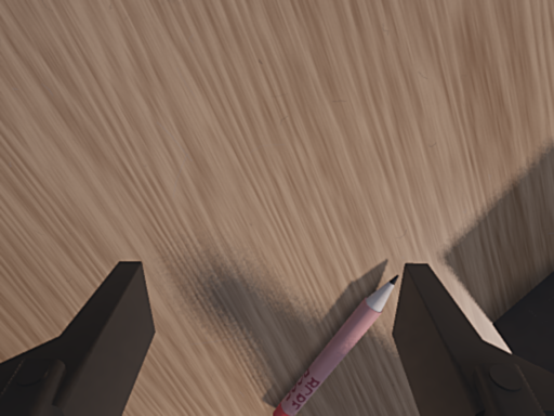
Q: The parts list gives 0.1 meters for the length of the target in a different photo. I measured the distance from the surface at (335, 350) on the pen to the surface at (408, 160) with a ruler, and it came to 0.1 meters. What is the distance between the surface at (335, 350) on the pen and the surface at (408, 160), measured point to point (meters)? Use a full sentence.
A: The surface at (335, 350) on the pen and the surface at (408, 160) are 0.1 meters apart.
